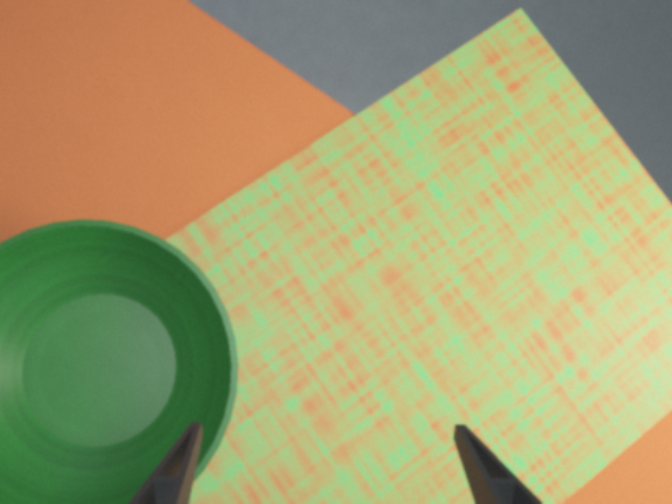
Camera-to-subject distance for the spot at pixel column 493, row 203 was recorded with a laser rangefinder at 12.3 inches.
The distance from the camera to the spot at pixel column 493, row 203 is 12.3 inches.
